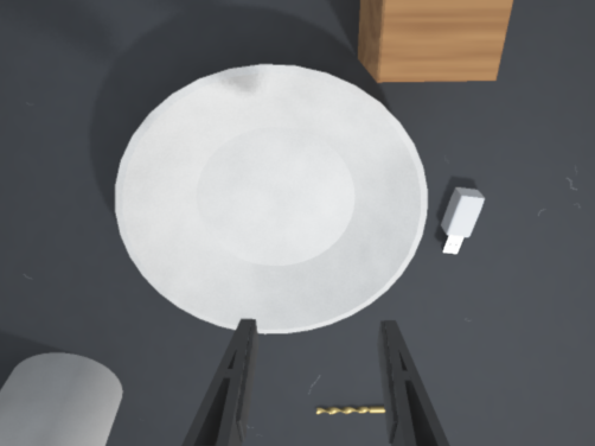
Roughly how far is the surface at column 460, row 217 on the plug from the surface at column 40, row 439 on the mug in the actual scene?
Around 24.5cm.
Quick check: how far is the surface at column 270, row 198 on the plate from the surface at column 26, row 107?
Around 11.3cm.
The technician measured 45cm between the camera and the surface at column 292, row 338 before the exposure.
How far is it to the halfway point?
22.5cm.
